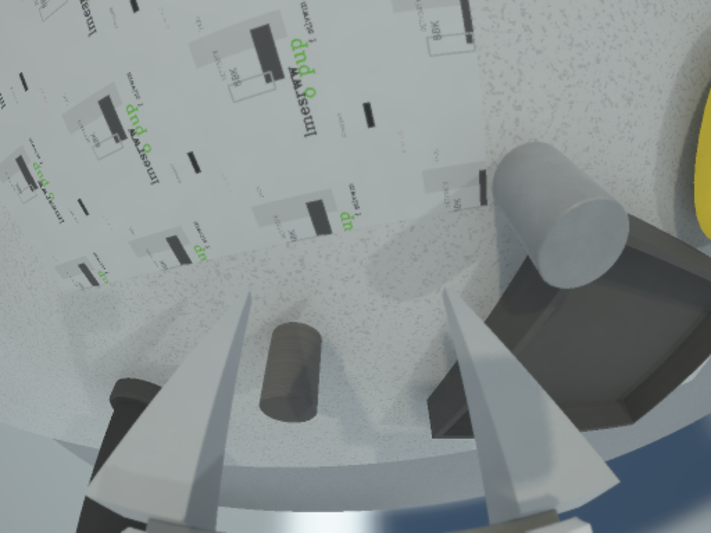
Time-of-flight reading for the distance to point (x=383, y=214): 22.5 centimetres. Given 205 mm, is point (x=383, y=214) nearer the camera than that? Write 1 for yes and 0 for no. 0
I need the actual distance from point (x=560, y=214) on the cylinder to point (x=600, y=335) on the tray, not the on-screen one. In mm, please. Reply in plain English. 254 mm
